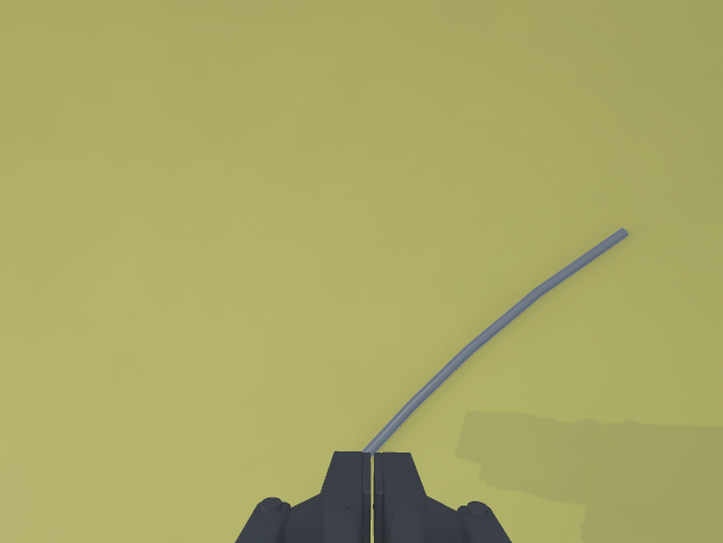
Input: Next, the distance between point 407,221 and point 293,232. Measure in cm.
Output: Approx. 5.1 cm.
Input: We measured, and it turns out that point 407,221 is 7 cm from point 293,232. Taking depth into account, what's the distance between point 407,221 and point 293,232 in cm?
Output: 7 cm.
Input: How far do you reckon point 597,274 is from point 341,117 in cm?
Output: Approx. 18.4 cm.
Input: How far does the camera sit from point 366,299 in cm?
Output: Approx. 30.5 cm.
